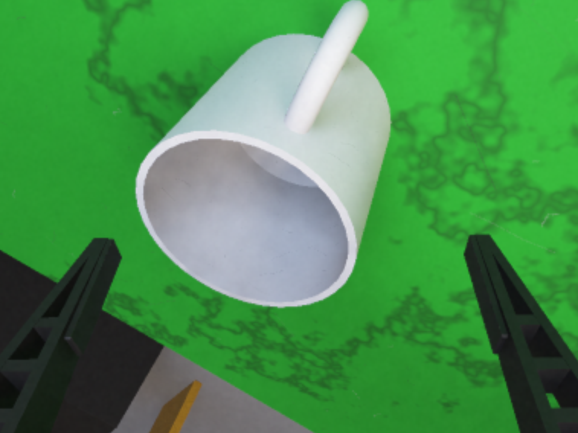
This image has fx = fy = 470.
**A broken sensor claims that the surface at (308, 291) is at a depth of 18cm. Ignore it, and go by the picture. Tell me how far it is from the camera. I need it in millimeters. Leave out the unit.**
200

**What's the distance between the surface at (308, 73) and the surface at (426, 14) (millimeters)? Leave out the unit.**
80

